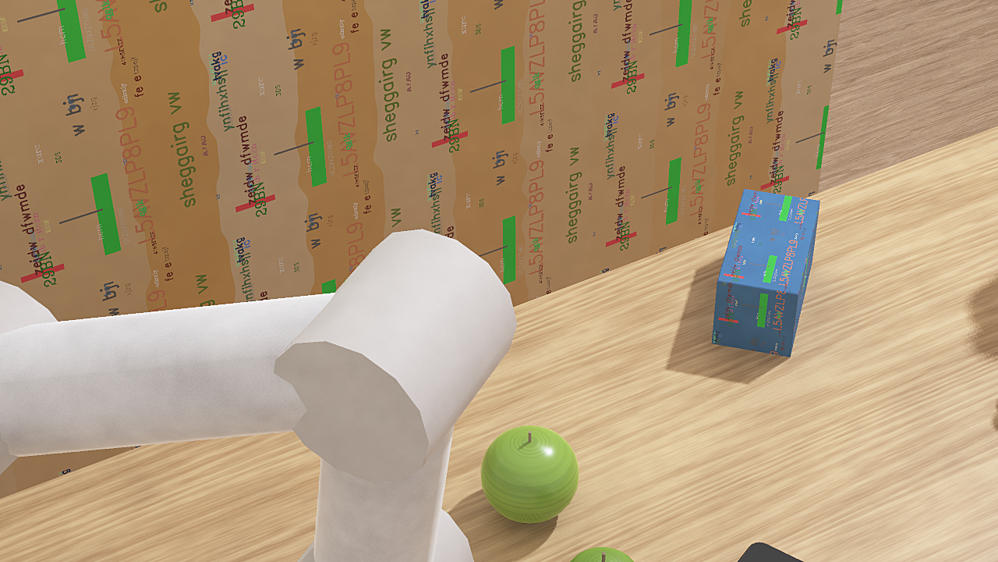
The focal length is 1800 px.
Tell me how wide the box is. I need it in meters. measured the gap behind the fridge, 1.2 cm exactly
~0.07 meters
